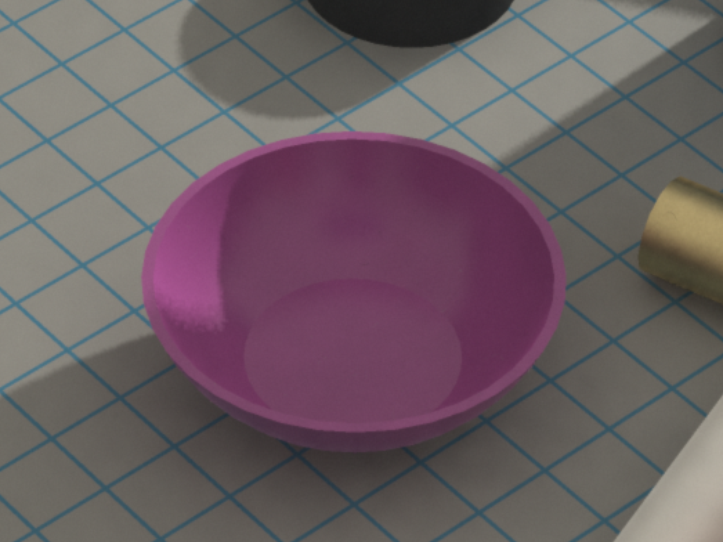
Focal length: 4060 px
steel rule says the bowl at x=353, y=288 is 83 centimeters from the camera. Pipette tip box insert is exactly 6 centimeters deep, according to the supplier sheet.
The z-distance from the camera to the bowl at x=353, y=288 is 83 centimeters.
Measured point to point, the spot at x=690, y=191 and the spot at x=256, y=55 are 11 centimeters apart.
